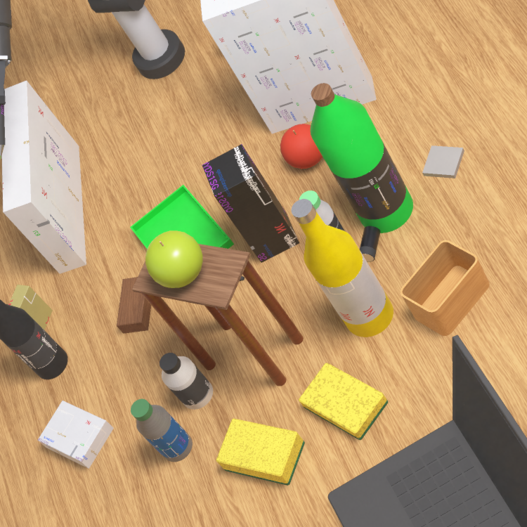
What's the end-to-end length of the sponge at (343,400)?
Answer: 0.11 m
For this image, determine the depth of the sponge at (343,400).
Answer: 2.09 m
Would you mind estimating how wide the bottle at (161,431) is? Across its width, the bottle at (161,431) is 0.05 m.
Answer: 0.05 m
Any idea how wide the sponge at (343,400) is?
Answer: 0.08 m
